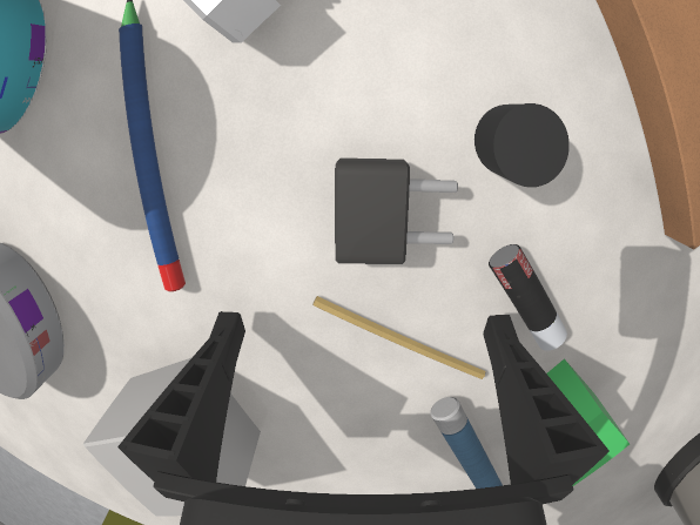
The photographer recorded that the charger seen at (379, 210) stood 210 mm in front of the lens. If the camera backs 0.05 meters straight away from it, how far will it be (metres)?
0.26 meters
